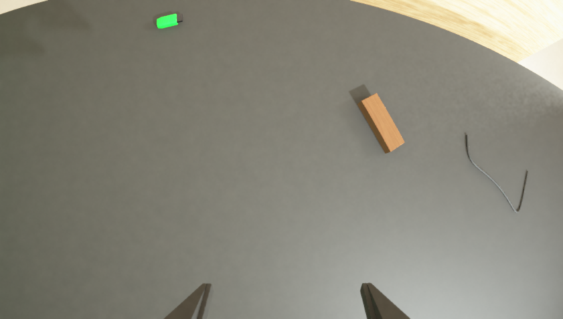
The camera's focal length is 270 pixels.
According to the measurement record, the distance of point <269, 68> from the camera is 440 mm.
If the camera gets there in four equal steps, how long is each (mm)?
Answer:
110 mm.
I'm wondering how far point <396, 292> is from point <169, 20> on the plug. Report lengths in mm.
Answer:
636 mm.
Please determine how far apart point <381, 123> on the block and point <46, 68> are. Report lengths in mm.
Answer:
659 mm.
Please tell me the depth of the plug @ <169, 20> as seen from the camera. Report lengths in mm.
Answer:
415 mm.
